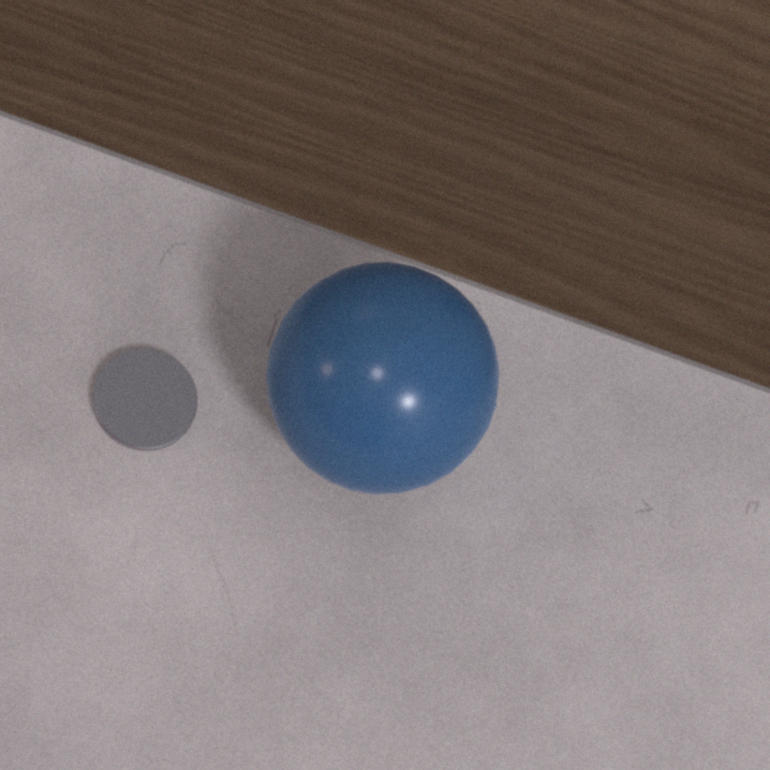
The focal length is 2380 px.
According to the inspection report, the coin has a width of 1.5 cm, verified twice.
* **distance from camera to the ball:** 31.5 cm
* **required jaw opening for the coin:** 1.5 cm
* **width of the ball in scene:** 3.1 cm
